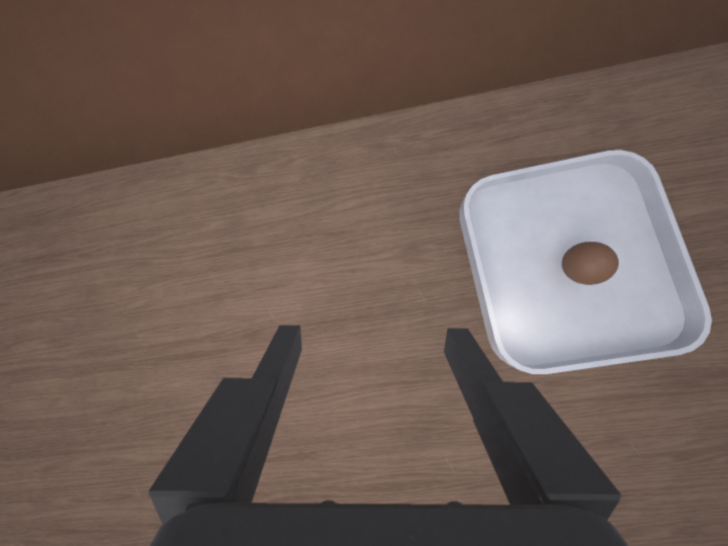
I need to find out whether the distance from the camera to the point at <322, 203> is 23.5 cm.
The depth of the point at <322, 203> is 30 cm.
